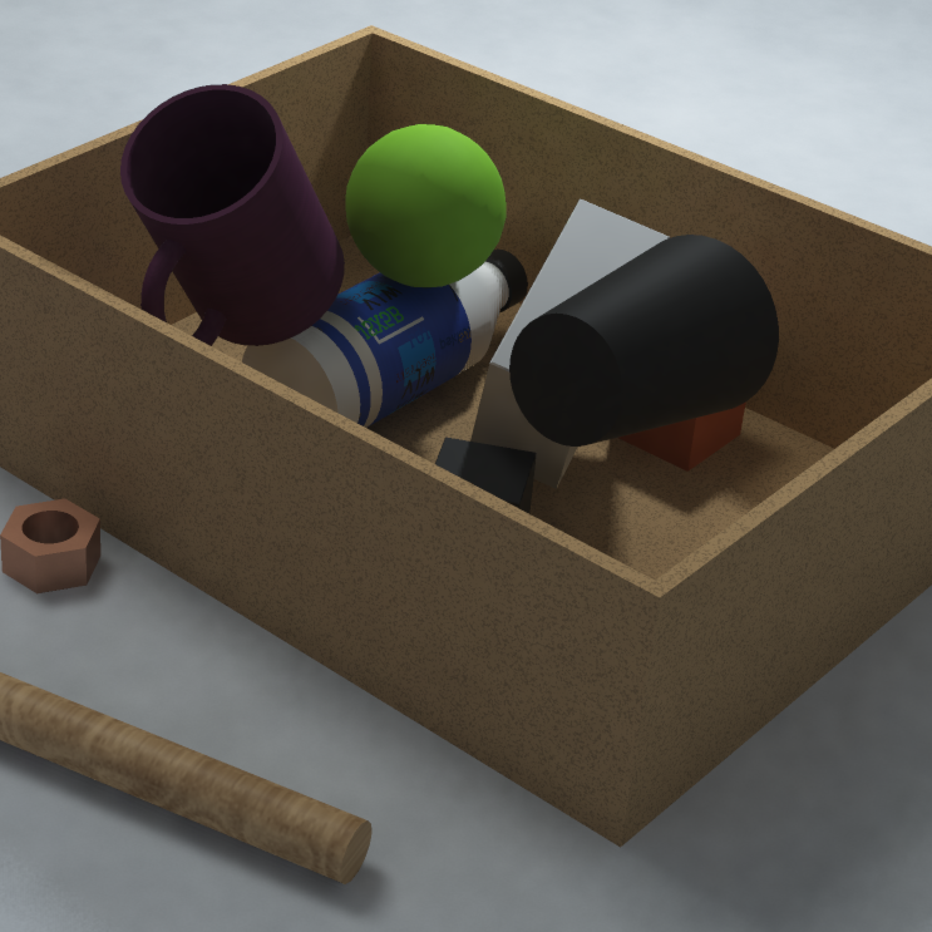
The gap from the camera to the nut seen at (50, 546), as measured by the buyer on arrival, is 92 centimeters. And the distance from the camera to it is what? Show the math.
Distance from the camera ≈ 92.0 cm (your figure)
There's nothing to calculate: the depth is 92.0 cm.
